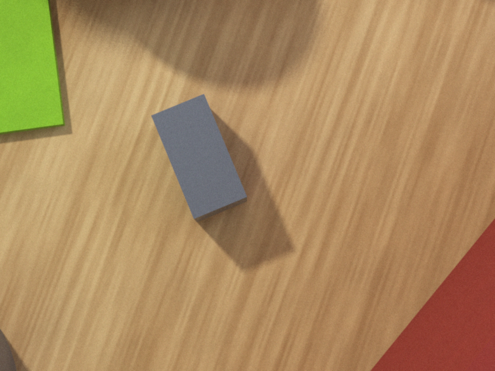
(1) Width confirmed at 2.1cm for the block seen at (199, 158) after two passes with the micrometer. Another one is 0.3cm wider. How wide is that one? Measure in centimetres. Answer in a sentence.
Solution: That would be 2.4cm.
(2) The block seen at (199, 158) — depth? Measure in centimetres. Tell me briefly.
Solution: Depth: 36.3cm.
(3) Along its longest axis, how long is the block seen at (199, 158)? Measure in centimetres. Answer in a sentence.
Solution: It's 4.3cm long.
